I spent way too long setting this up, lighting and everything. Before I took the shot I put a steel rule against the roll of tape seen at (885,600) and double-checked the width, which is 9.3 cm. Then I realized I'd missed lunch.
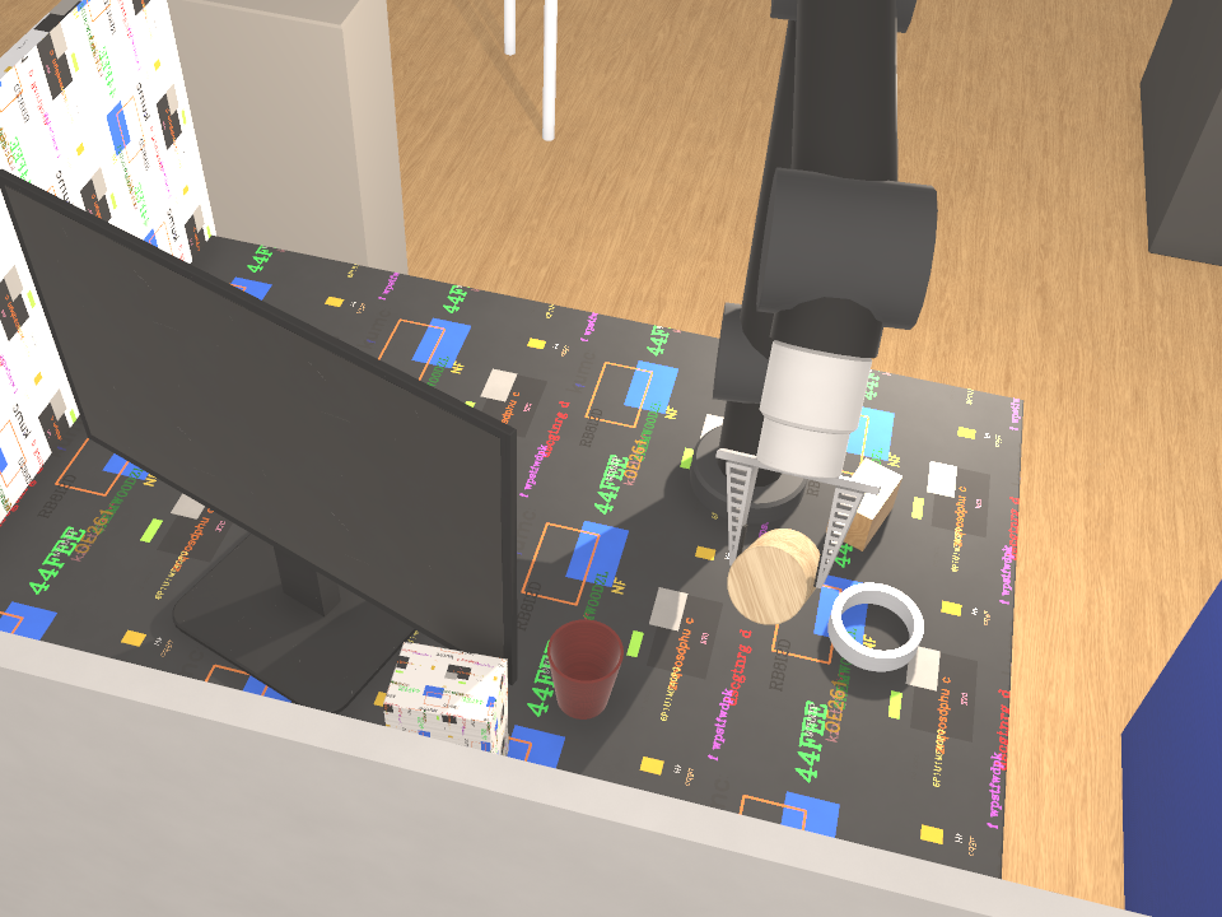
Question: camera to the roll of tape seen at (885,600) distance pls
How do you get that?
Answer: True size ≈ 9.3 cm (given)
Opposite edges: (831, 610), (918, 643)
Size in the image = √((918 − 831)² + (643 − 610)²) = 93 px
Focal length ≈ 1320 px
Depth = focal length × true size / size in the image = 1320 × 9.3 / 93 = 132.0 cm
